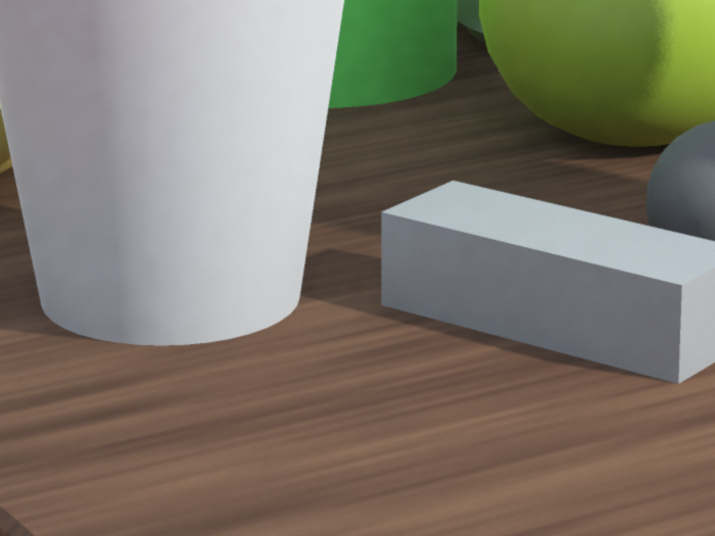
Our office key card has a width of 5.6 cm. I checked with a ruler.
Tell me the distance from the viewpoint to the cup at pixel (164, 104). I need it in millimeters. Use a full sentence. The cup at pixel (164, 104) has a depth from the camera of 577 mm.
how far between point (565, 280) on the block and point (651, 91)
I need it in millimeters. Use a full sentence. Taking depth into account, point (565, 280) on the block and point (651, 91) are 113 mm apart.
